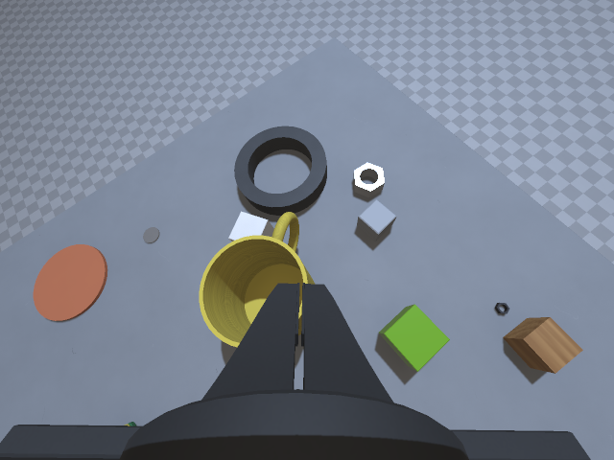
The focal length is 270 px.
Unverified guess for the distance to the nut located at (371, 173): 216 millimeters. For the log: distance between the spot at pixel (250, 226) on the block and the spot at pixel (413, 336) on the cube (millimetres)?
184 millimeters

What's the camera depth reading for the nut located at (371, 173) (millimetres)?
317 millimeters

